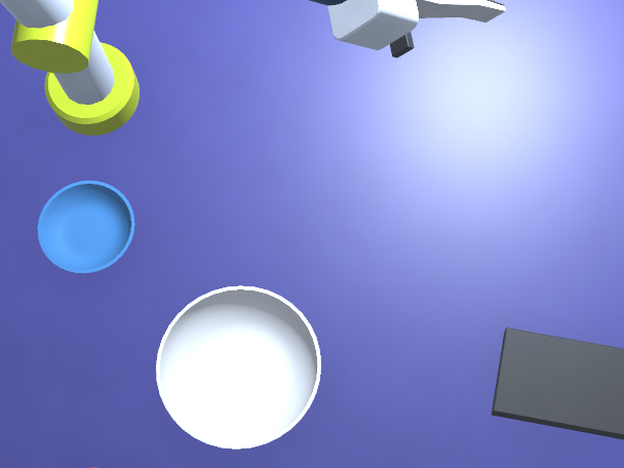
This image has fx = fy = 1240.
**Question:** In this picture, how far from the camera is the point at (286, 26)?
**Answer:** 1154 mm

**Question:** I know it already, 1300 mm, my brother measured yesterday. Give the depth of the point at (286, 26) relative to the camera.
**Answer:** 1300 mm

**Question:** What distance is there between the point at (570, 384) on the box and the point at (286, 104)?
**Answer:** 402 mm

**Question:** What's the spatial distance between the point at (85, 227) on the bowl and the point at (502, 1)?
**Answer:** 491 mm

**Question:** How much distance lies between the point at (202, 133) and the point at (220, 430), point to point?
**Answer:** 307 mm

